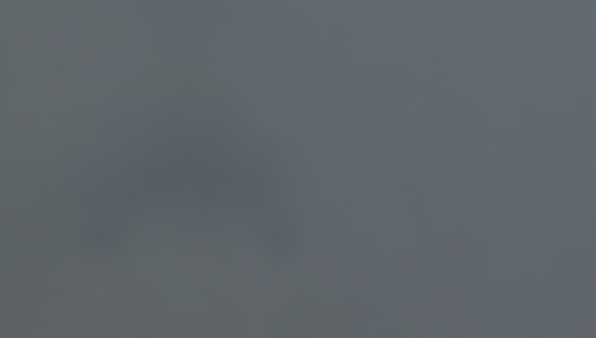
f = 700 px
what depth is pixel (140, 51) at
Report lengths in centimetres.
21.1 centimeters
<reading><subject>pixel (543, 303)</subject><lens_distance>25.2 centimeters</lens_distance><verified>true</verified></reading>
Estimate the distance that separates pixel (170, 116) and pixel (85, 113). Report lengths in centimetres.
2.6 centimeters
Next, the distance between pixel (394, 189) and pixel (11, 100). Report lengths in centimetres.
12.5 centimeters
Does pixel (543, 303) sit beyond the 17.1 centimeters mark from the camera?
yes
